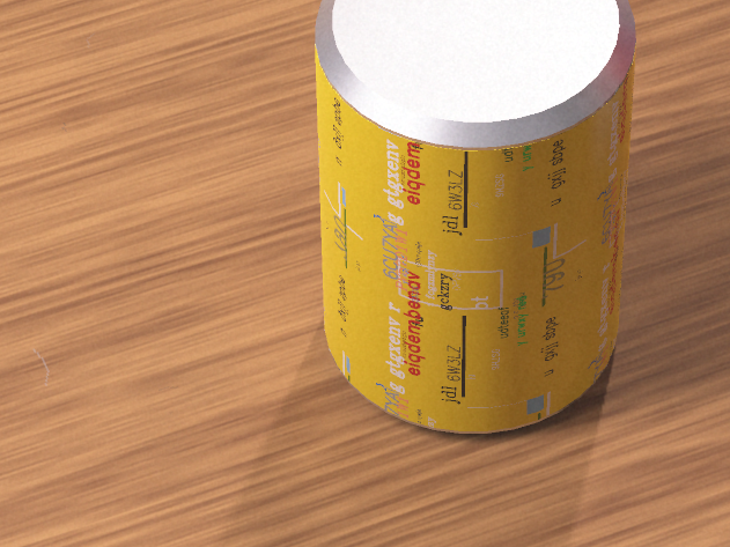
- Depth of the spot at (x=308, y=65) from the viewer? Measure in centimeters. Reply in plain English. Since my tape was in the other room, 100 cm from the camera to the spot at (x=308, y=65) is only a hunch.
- Roughly 95 cm.
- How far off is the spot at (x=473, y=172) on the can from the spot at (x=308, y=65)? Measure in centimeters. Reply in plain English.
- That's roughly 16.9 cm.
